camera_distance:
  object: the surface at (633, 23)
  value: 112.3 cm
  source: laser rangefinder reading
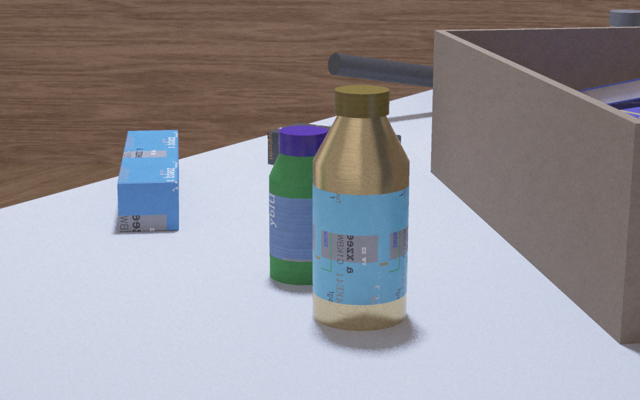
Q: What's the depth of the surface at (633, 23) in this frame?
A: 112.3 cm
